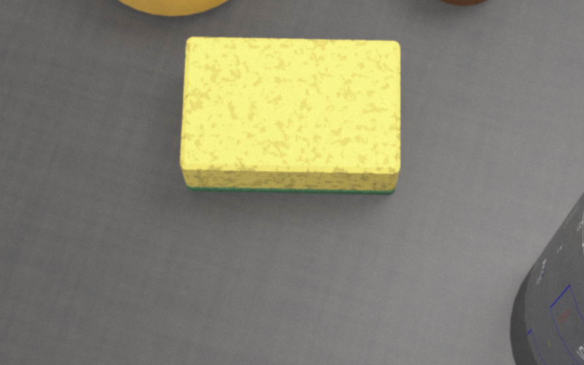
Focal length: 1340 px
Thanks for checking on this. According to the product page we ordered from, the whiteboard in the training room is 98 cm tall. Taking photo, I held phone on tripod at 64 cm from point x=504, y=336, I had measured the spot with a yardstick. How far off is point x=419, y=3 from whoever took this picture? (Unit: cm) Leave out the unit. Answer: 69
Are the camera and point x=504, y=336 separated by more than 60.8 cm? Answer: yep
